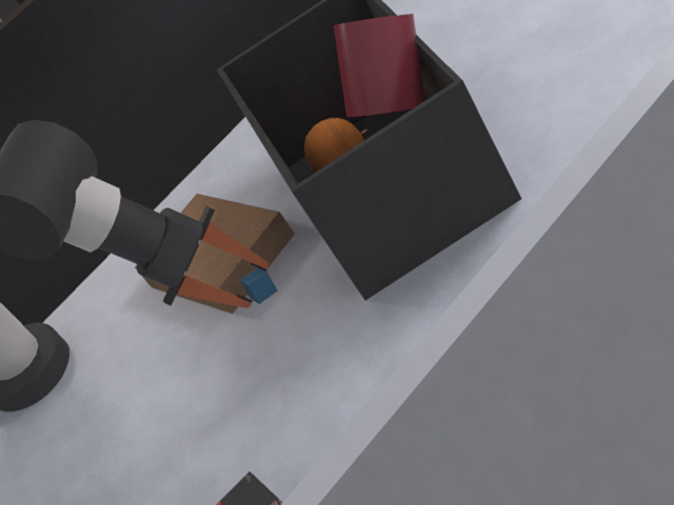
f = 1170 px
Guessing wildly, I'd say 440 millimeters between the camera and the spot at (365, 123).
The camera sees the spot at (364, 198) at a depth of 1181 millimeters.
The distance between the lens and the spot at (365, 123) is 1470 millimeters.
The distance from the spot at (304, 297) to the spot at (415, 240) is 151 millimeters.
